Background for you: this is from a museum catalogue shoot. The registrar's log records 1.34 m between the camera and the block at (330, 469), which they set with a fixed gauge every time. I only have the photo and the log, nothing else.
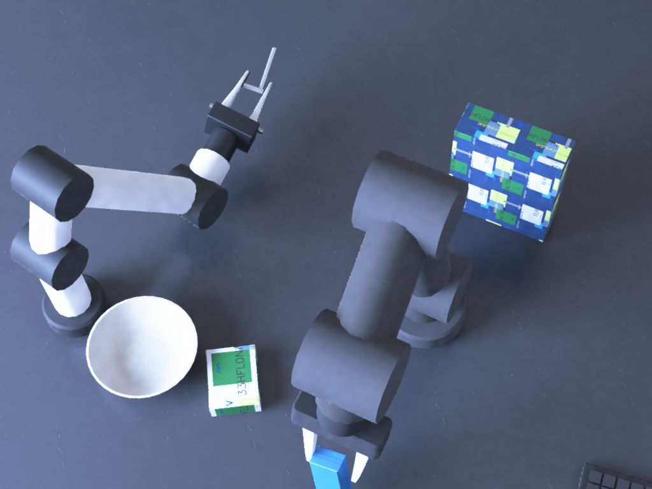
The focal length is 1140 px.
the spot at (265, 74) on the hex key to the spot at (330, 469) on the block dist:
0.62 m
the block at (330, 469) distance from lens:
1.34 m
